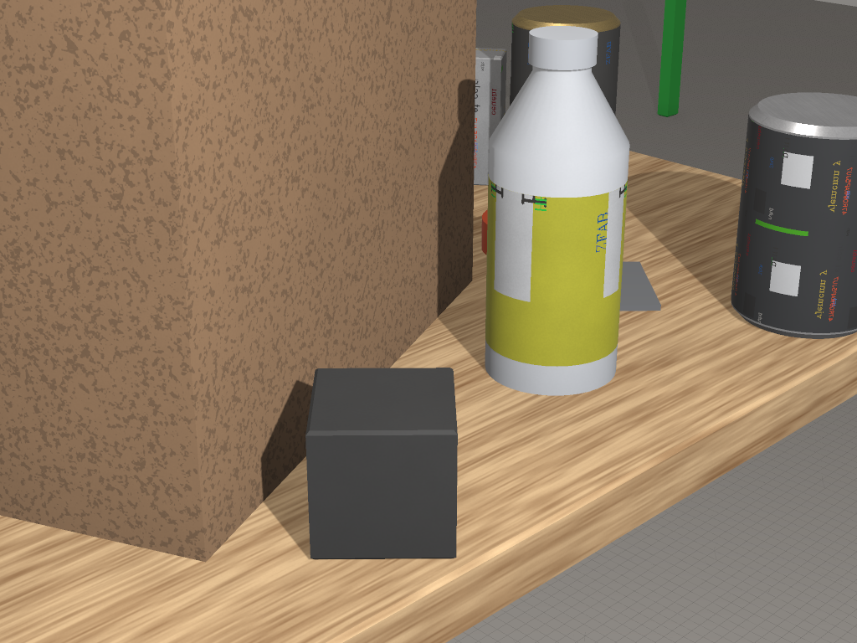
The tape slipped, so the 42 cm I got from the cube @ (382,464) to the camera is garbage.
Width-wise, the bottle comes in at 6.2 cm.
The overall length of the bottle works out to 16.6 cm.
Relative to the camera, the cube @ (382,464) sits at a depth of 49.9 cm.
